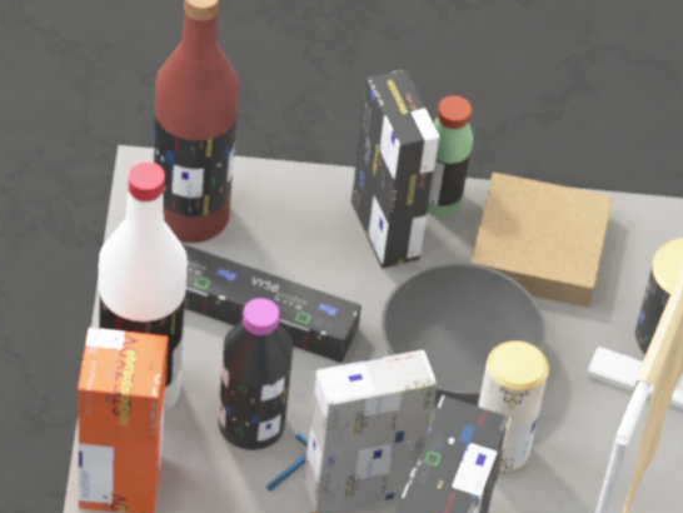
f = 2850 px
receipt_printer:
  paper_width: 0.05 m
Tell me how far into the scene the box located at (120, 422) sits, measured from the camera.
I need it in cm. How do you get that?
True size: about 7.2 cm
Opposite edges: (79, 420), (162, 424)
Apparent size = sqrt((162 - 79)^2 + (424 - 420)^2) = 83 px
Distance = focal length * true size / apparent size = 2850 * 7.2 / 83 = 247.2 cm
